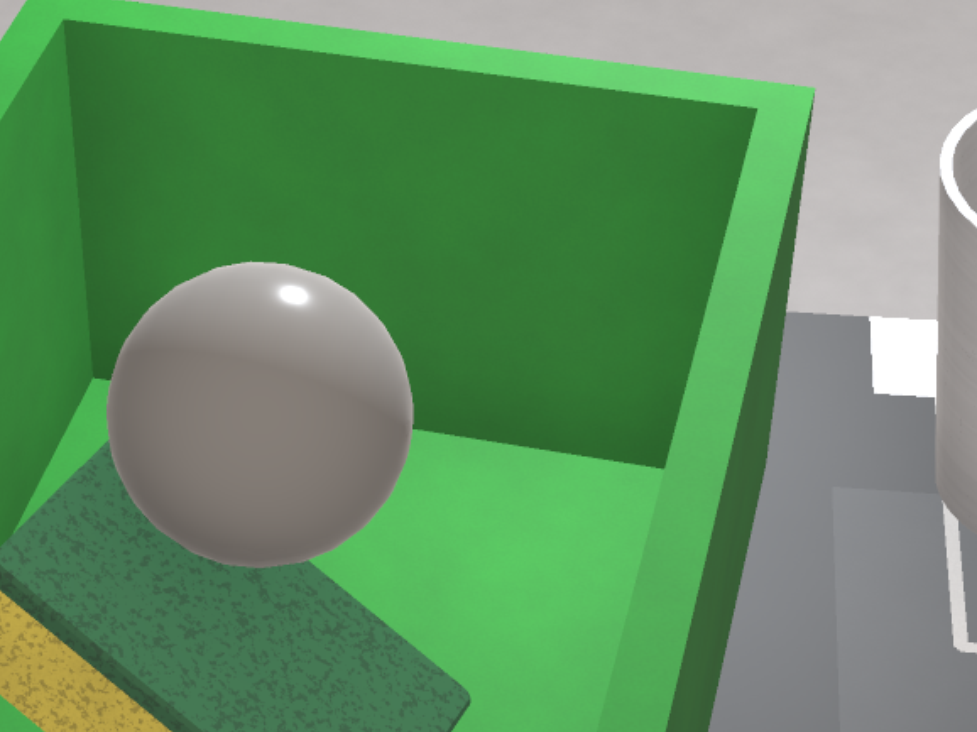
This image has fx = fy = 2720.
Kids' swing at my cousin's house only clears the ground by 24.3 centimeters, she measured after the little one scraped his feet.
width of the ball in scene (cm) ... 6.5
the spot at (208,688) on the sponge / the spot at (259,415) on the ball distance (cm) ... 6.3
